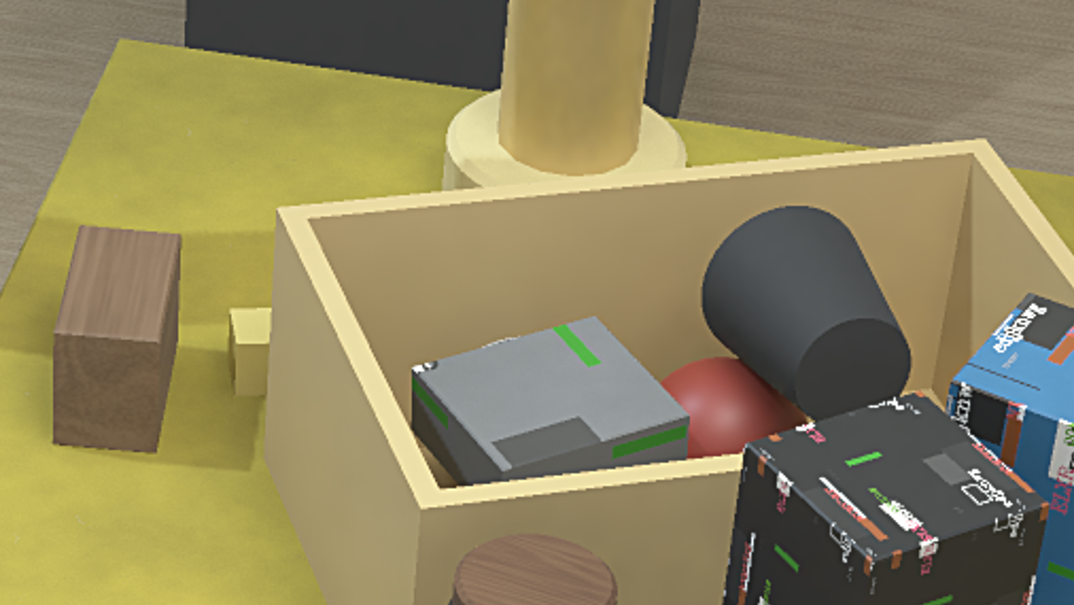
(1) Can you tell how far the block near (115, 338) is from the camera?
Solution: Roughly 1.56 meters.
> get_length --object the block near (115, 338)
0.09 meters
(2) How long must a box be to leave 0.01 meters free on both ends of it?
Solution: 0.11 meters.
